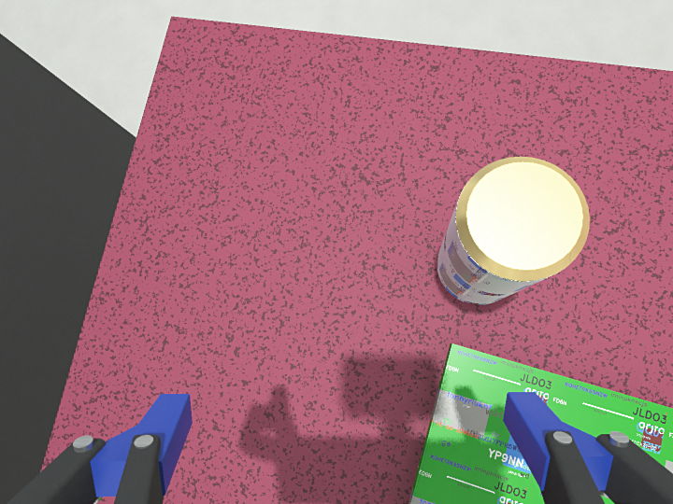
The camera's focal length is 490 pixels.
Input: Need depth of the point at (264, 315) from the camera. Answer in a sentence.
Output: Relative to the camera, the point at (264, 315) sits at a depth of 34.4 cm.
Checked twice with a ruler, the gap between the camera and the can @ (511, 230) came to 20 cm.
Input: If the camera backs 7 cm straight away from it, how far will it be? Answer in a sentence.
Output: Going by the figure you gave, it's 27 cm.
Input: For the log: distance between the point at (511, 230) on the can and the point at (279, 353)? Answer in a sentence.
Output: A string stretched from the point at (511, 230) on the can to the point at (279, 353) would measure 19.4 cm.
